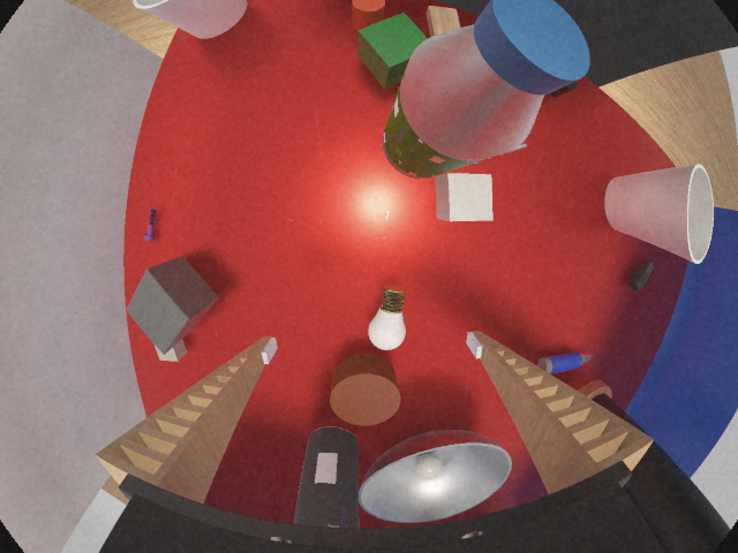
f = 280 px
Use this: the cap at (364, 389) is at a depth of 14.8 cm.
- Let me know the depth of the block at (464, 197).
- ~12.2 cm
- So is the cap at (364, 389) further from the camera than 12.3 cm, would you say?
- yep
